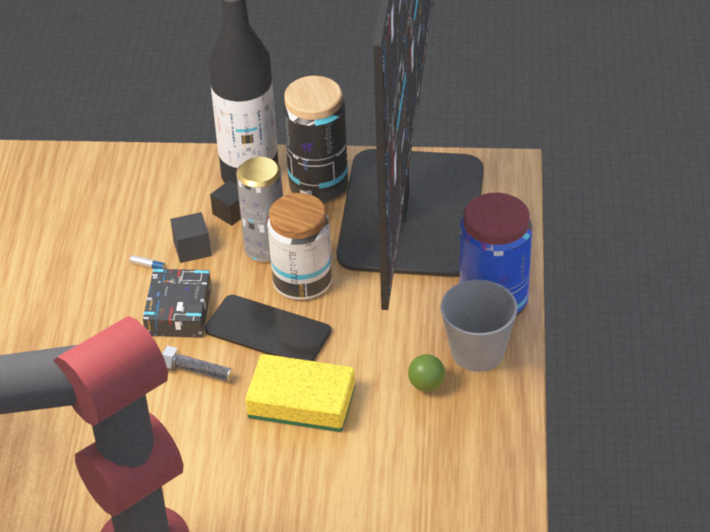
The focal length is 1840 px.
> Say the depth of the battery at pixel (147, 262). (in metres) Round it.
The camera is 2.3 meters from the battery at pixel (147, 262).
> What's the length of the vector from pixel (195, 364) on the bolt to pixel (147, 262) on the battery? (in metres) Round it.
Just about 0.2 meters.
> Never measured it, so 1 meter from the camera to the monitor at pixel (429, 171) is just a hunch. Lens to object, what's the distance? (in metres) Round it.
That's 2.4 meters.
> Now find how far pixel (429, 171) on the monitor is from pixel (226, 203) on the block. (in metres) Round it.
roughly 0.3 meters
